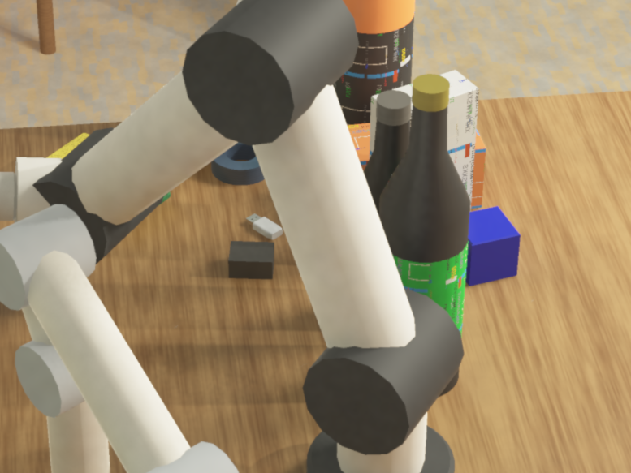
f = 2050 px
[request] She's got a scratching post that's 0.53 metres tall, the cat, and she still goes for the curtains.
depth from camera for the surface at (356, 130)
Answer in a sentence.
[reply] The depth is 2.01 metres.
